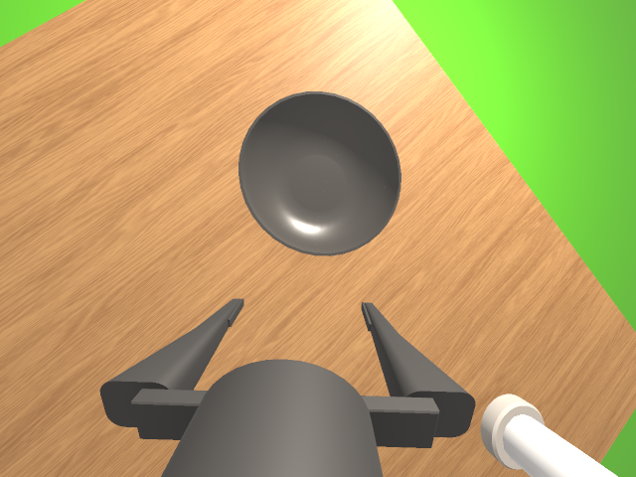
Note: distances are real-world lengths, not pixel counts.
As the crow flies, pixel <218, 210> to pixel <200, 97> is 13.5 cm.
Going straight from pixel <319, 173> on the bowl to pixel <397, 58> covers 20.6 cm.
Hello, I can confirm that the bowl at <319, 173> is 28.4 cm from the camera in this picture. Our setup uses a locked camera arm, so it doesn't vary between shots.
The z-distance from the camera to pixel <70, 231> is 23.7 cm.
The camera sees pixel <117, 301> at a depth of 24.2 cm.
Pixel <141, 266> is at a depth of 24.8 cm.
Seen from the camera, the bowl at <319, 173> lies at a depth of 28.4 cm.
